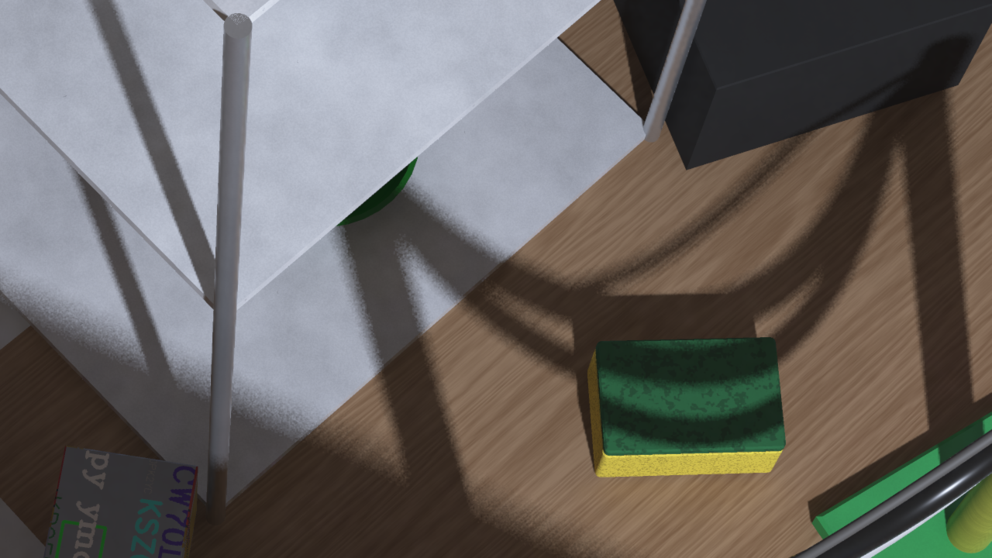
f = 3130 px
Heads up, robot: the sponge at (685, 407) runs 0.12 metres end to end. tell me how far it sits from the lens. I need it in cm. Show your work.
Actual span = 12.0 cm (as stated)
Edges: (590, 409), (781, 404)
Span in the image = √((781 − 590)² + (409 − 404)²) = 191 px
Distance from the camera = focal length × actual span / span in the image = 3130 × 12.0 / 191 = 196.6 cm
